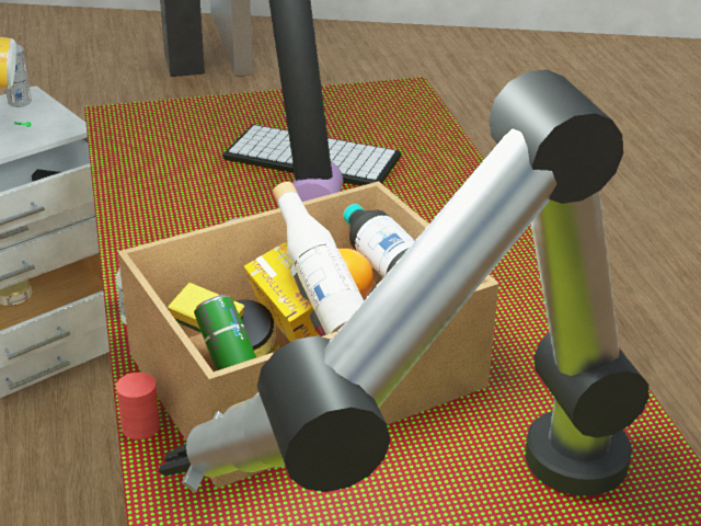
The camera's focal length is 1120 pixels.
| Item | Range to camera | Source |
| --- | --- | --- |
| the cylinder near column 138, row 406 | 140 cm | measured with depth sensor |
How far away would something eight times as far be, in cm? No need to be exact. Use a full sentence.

That would be 1120 cm.

